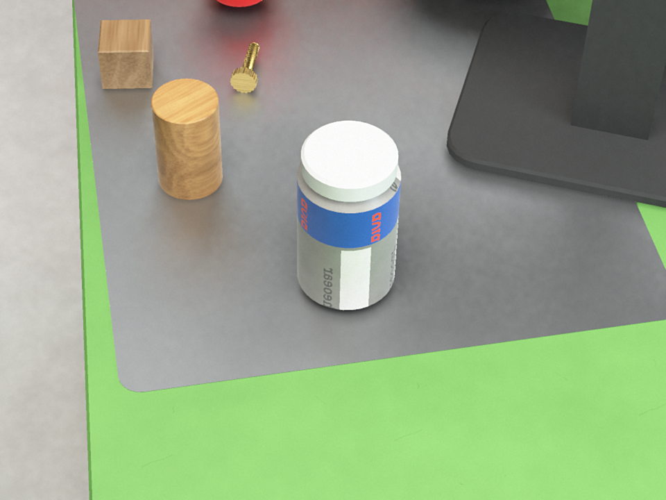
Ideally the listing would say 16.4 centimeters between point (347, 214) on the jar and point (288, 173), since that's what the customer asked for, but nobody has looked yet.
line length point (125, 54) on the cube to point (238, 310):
23 centimeters
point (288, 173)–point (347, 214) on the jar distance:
16.3 centimeters
